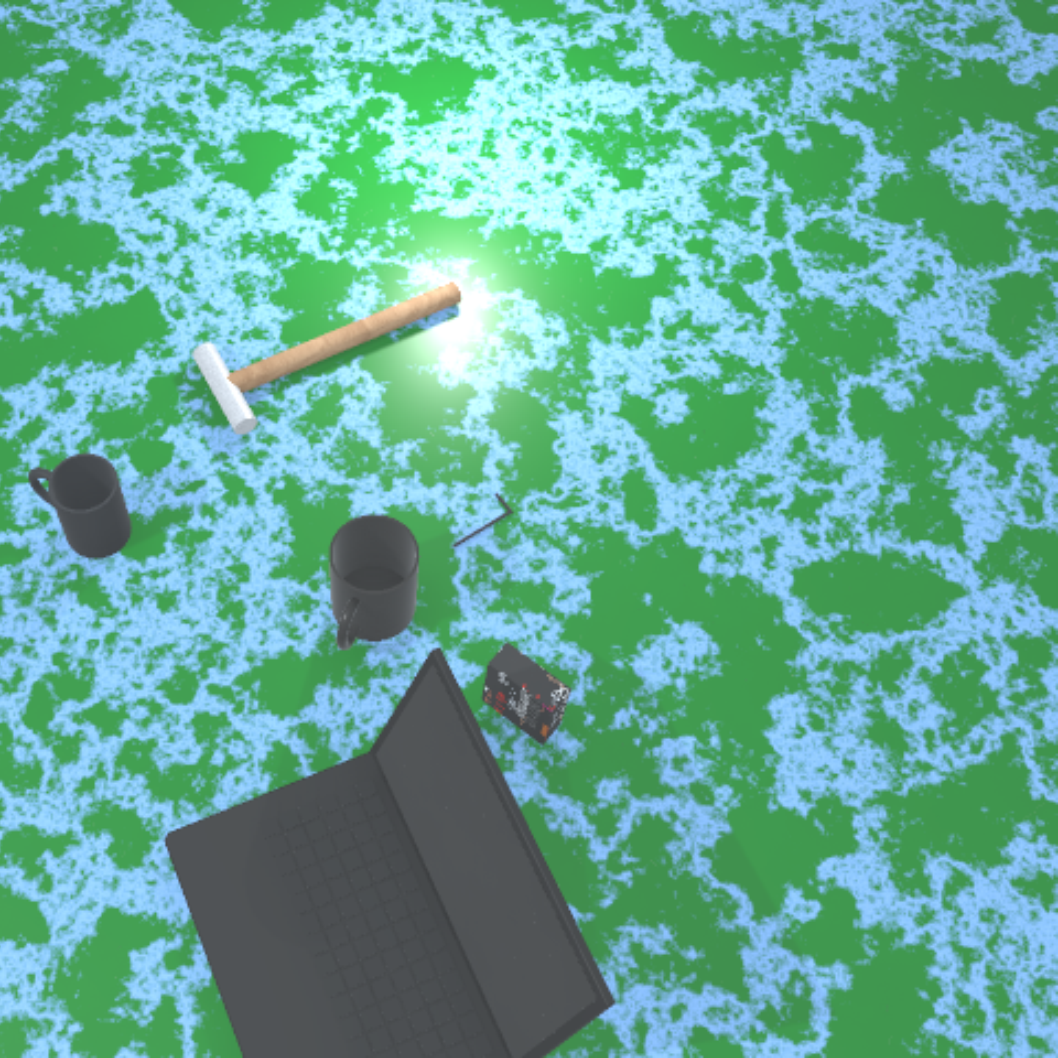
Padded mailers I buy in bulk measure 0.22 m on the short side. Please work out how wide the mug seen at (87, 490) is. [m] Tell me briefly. The mug seen at (87, 490) has a width of 0.06 m.
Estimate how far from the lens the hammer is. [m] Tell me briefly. The hammer is at a depth of 1.55 m.
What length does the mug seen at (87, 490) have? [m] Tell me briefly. The true length of the mug seen at (87, 490), not its pixel size, is 0.1 m.
